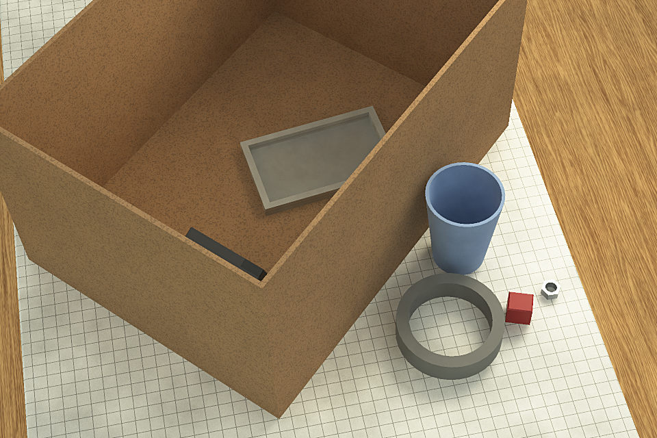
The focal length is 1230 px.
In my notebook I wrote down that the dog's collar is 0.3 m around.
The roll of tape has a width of 0.097 m.
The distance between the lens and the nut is 1.155 m.
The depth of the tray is 1.244 m.
